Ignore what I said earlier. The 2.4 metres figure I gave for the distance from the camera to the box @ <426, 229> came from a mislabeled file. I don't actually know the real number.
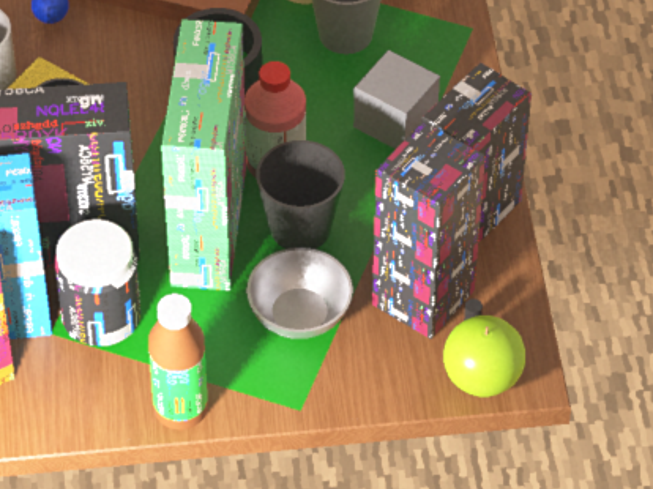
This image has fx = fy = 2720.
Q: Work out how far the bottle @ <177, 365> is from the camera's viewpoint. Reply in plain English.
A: About 2.5 metres.
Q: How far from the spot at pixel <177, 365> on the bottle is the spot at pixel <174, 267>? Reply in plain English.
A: About 0.2 metres, straight-line.
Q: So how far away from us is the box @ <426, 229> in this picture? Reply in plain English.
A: Roughly 2.5 metres.
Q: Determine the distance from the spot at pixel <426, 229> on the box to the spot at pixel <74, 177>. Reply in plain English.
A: It comes to 0.3 metres.
